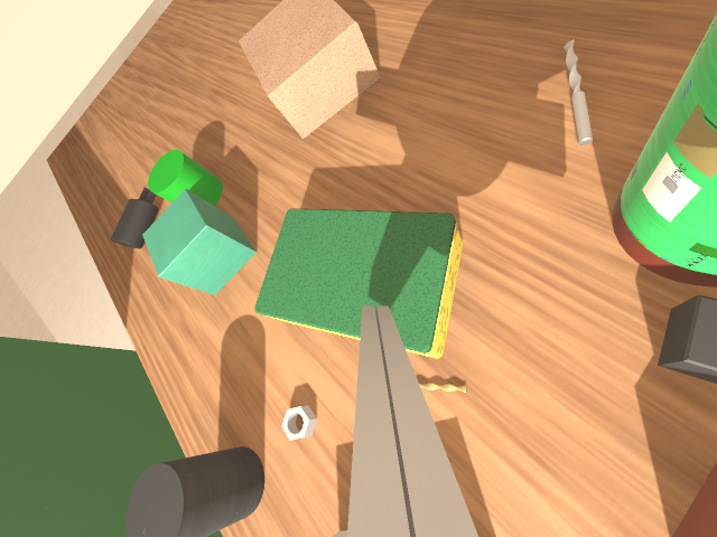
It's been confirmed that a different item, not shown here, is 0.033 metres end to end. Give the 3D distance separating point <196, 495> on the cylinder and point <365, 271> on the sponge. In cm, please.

Approx. 12.9 centimetres

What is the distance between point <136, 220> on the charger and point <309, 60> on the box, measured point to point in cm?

Approx. 21.7 centimetres

